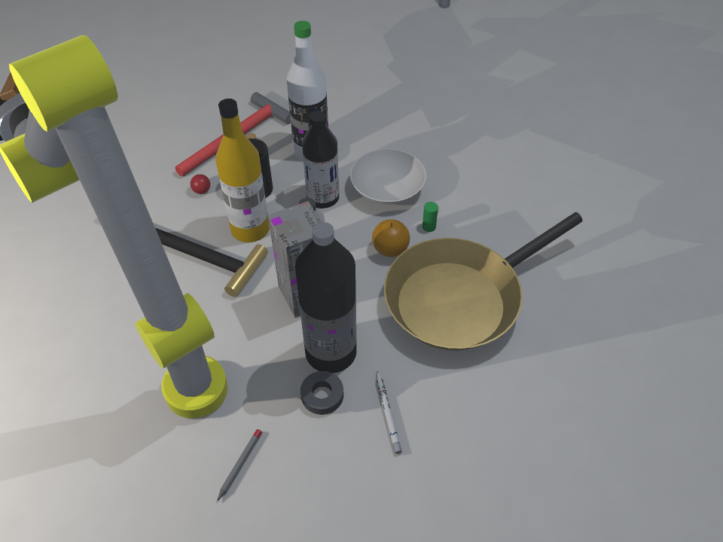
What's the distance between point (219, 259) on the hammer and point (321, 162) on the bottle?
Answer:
25.9 centimeters
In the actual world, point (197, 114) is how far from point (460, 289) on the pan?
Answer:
73.2 centimeters
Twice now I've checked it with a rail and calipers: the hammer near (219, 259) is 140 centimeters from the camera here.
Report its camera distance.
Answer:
140 centimeters
